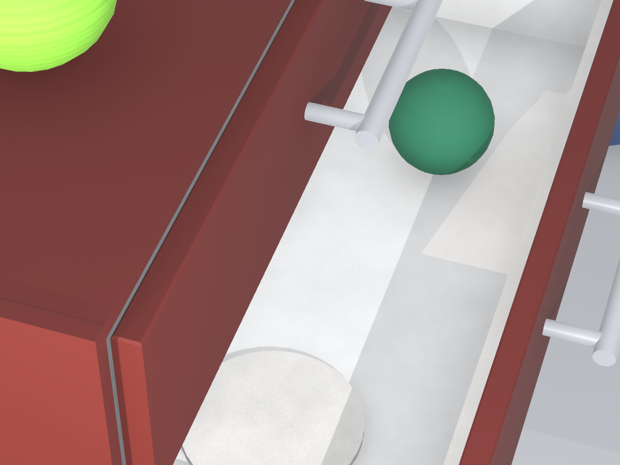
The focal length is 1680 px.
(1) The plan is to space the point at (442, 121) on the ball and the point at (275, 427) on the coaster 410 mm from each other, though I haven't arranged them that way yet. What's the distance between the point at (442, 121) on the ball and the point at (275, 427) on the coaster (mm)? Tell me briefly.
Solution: About 192 mm apart.
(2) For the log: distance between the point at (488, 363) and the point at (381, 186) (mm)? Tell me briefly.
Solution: About 201 mm, straight-line.
